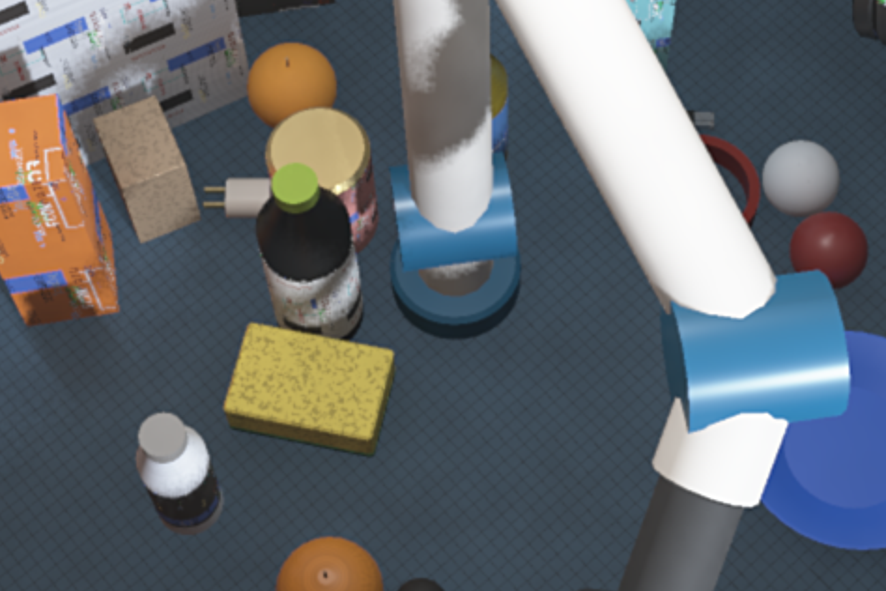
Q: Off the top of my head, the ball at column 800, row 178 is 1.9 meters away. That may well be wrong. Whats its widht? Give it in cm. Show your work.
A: Depth ≈ 147.1 cm
Opposite edges: (763, 178), (838, 178)
Apparent size = 838 − 763 = 75 px
Focal length ≈ 2010 px
Physical size = depth × apparent size / focal length = 147.1 × 75 / 2010 = 5.5 cm
